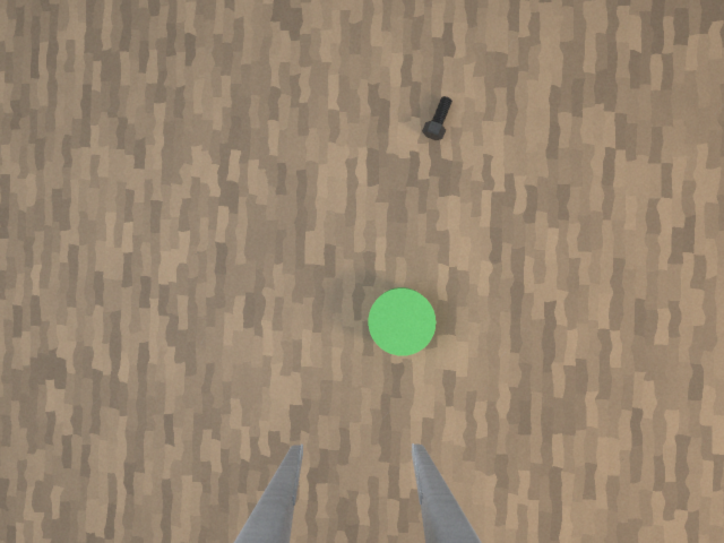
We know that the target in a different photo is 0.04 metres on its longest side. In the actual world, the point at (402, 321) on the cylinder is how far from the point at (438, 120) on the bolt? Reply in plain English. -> Between the point at (402, 321) on the cylinder and the point at (438, 120) on the bolt, the distance is 0.163 metres.
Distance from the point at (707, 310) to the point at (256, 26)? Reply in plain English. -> The point at (256, 26) and the point at (707, 310) are 0.437 metres apart.
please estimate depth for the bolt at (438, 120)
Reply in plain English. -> In camera coordinates, the bolt at (438, 120) has a depth of 0.326 metres.
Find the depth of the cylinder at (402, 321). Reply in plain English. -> The distance between the lens and the cylinder at (402, 321) is 0.311 metres.
